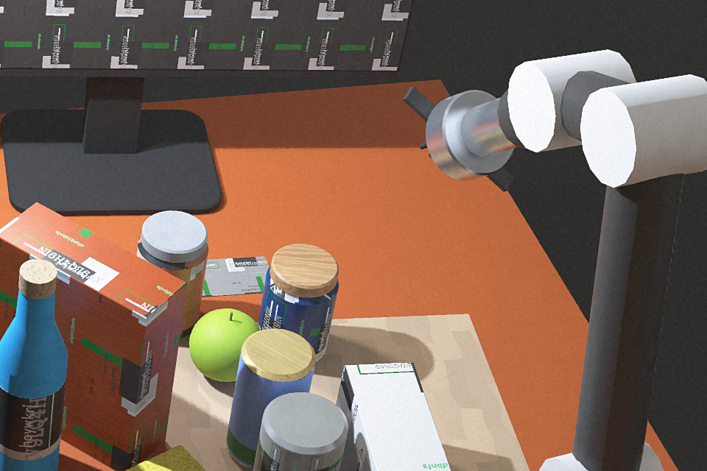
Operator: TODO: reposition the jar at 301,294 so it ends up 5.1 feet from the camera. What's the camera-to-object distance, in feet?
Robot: 6 feet
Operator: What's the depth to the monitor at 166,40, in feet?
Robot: 6.5 feet
